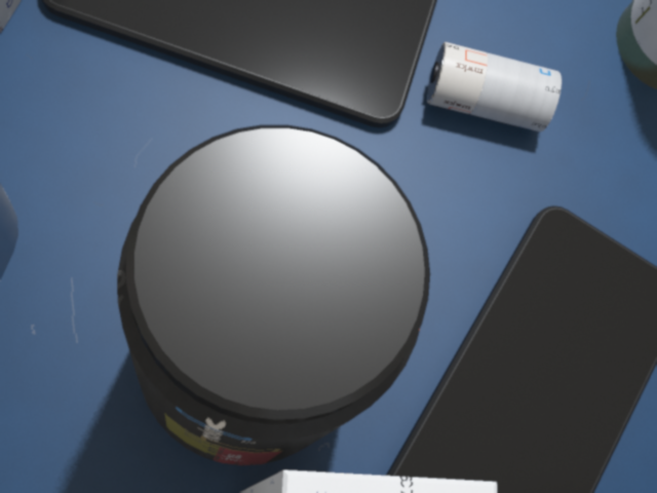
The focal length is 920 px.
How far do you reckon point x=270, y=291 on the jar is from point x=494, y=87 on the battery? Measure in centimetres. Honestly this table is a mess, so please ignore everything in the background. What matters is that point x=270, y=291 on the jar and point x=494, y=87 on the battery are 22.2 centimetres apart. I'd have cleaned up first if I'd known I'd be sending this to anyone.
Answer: 22.2cm
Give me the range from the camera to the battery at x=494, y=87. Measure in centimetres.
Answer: approx. 44.1cm
